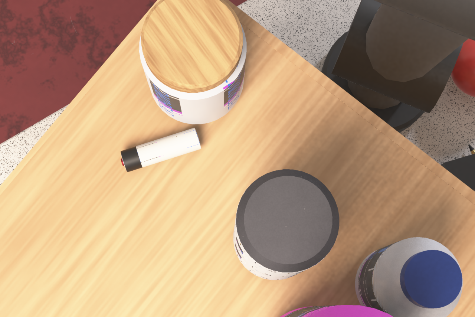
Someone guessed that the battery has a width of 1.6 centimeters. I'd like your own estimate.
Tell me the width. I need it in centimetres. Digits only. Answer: 1.4
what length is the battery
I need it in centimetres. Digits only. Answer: 5.1
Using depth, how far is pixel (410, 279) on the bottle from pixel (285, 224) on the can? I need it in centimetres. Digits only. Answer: 7.2
